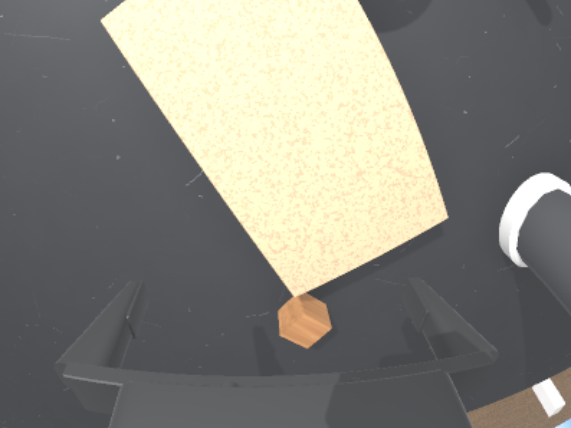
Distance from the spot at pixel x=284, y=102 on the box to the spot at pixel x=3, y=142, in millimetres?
215 millimetres

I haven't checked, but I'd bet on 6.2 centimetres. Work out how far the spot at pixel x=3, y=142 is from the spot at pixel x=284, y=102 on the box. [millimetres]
215 millimetres

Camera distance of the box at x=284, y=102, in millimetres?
177 millimetres

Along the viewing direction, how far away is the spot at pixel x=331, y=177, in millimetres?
199 millimetres

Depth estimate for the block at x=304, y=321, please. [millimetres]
250 millimetres

